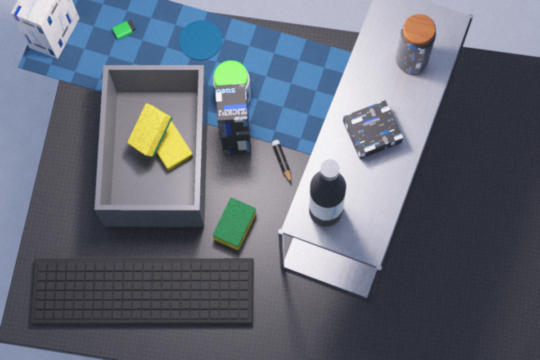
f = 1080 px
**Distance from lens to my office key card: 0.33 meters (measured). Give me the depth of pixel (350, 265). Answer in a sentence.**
That's 2.12 meters.

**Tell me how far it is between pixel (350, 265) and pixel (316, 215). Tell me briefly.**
roughly 0.32 meters

